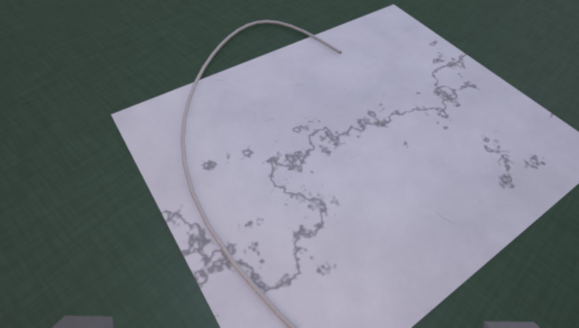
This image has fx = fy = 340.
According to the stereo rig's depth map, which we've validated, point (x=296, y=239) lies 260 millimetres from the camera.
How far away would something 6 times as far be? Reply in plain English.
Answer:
That comes to 1560 millimetres.
